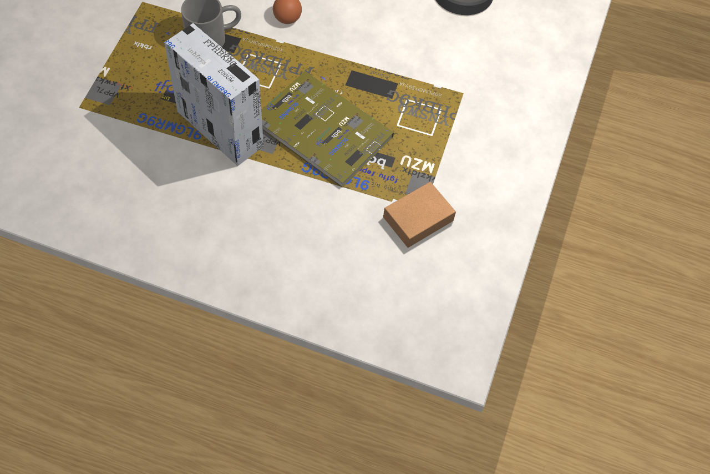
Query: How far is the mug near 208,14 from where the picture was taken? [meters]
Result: 1.8m
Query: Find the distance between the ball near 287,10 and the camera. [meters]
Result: 1.8m
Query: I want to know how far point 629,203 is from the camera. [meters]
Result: 2.6m
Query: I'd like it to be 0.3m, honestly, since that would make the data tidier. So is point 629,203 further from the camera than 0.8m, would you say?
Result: Yep
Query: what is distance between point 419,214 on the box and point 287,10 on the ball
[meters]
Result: 0.5m
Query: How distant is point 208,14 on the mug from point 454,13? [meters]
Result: 0.5m
